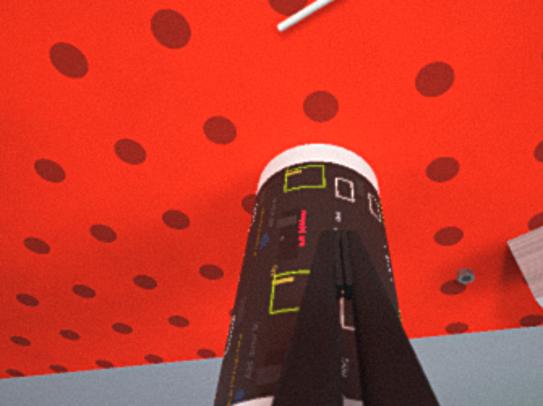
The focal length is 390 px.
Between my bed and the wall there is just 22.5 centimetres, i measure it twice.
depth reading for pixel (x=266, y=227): 16.7 centimetres
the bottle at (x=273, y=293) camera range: 13.8 centimetres
